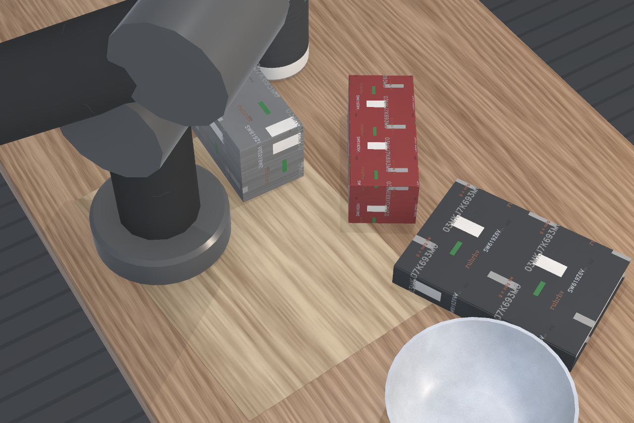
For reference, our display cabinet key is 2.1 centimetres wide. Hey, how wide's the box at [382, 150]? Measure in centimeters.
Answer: Roughly 6.3 centimetres.
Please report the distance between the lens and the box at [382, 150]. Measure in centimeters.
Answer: Its depth is about 106.2 centimetres.
